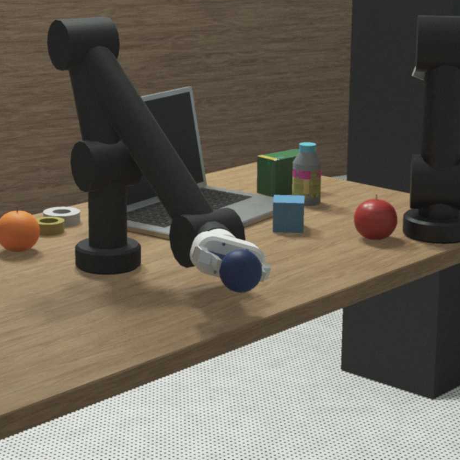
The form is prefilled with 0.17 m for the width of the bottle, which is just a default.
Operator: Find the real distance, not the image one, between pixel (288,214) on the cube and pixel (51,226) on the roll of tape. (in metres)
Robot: 0.4
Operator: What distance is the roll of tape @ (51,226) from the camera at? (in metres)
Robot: 2.2
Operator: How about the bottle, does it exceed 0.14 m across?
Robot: no
